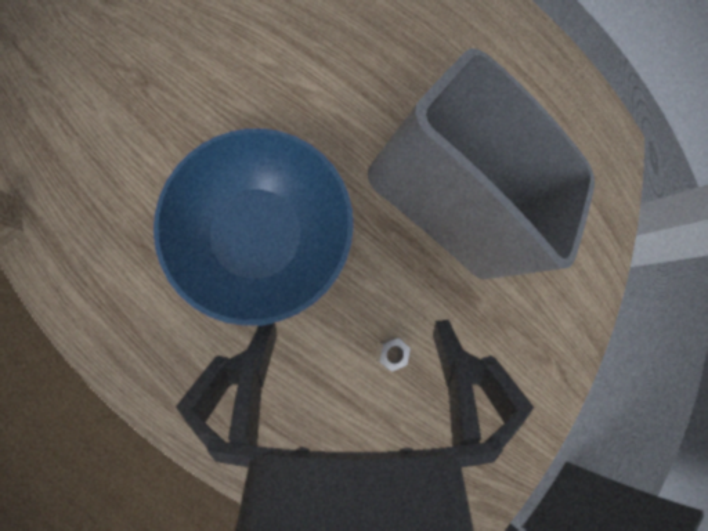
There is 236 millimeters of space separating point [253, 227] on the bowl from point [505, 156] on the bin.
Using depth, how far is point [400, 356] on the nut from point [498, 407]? 103 millimeters
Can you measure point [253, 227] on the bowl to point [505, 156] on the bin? 236 millimeters
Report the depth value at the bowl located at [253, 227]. 222 millimeters
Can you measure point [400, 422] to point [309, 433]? 76 millimeters
